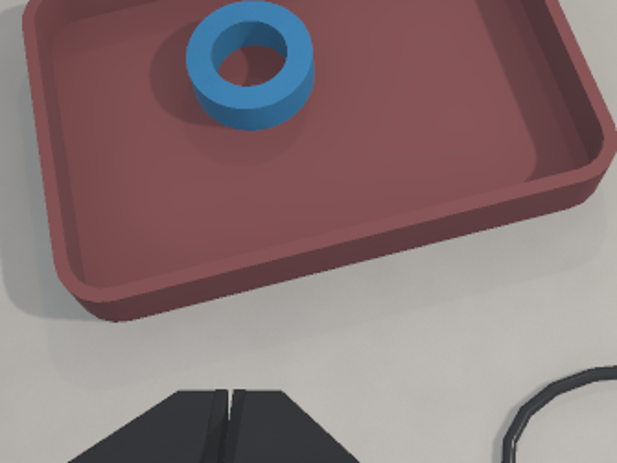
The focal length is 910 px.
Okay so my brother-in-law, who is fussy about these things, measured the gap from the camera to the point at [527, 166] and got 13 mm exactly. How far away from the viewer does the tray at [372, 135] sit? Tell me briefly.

Its depth is about 379 mm.

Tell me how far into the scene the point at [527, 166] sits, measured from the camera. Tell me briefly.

Roughly 370 mm. The 13 mm figure must have the wrong number or unit.

